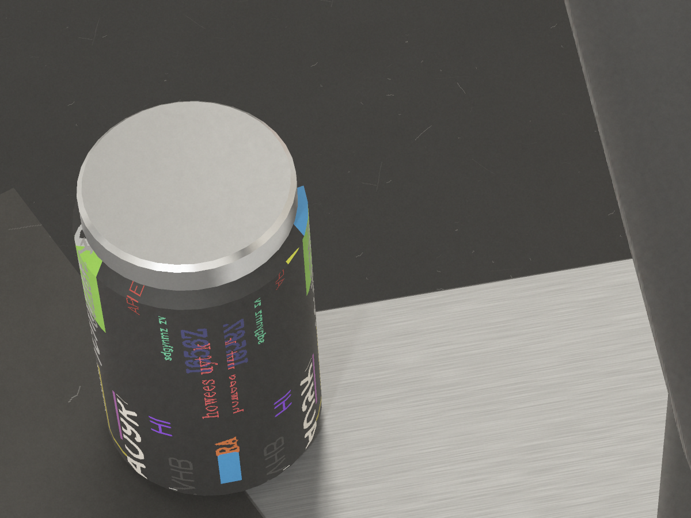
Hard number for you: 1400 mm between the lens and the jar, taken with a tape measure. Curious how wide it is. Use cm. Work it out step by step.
Depth ≈ 140.0 cm (as stated)
Edge pixels: (88, 318), (313, 278)
Apparent span = sqrt((313 - 88)^2 + (318 - 278)^2) = 229 px
Focal length ≈ 2840 px
Actual span = depth * apparent span / focal length = 140.0 * 229 / 2840 = 11.3 cm
